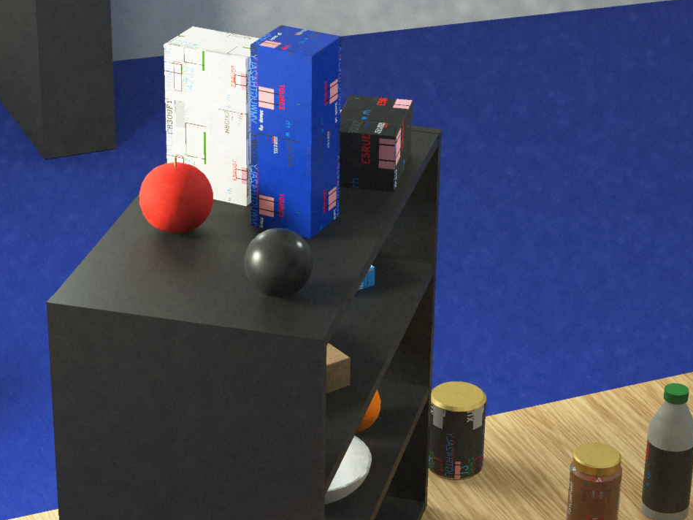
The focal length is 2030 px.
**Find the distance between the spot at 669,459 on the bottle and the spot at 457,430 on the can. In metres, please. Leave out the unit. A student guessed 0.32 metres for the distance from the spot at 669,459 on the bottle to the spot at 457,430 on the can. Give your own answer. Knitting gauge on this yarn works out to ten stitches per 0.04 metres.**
0.27

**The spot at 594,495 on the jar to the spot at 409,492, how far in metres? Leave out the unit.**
0.24

